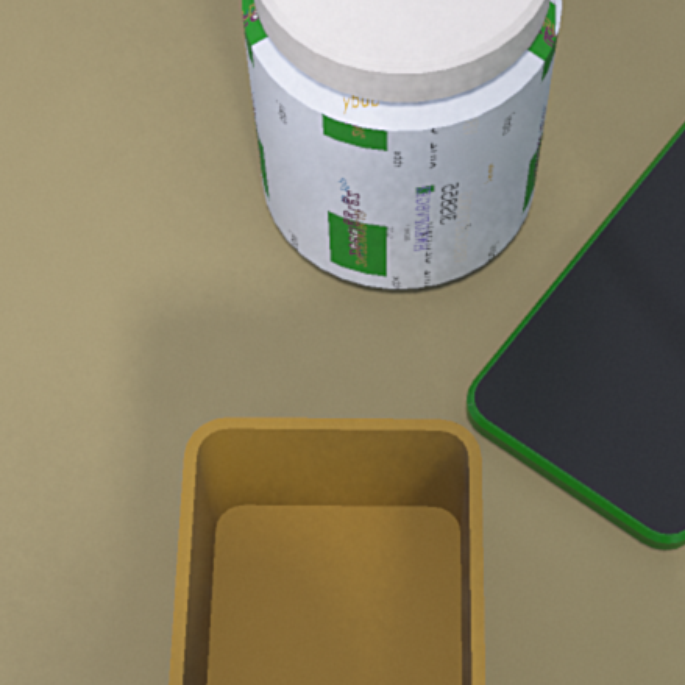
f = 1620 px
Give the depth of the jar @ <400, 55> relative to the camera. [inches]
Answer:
approx. 15.1 inches
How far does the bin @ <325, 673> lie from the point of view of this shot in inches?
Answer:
approx. 16.4 inches
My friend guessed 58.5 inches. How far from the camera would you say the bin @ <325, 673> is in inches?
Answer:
approx. 16.4 inches
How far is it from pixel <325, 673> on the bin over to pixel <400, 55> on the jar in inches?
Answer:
approx. 6.2 inches
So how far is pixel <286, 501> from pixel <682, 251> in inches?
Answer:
approx. 5.3 inches
